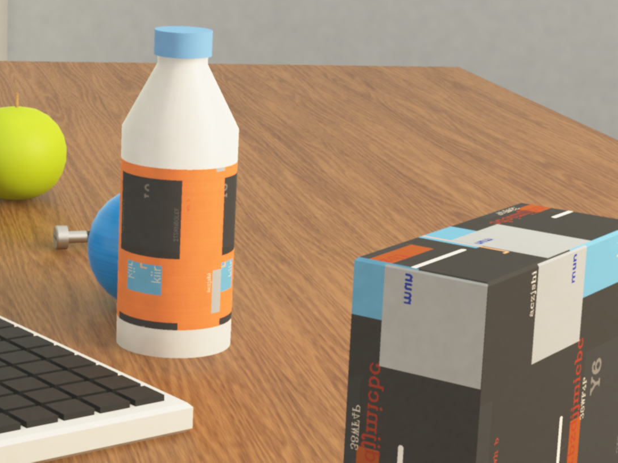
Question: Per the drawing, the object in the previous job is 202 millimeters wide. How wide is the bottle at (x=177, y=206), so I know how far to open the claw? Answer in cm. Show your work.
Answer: Distance from the camera ≈ 95.7 cm
Endpoints: (120, 190), (235, 193)
Span in pixels = √((235 − 120)² + (193 − 190)²) = 115 px
Focal length ≈ 1840 px
Real span = distance from the camera × span in pixels ÷ focal length = 95.7 × 115 ÷ 1840 = 6.0 cm
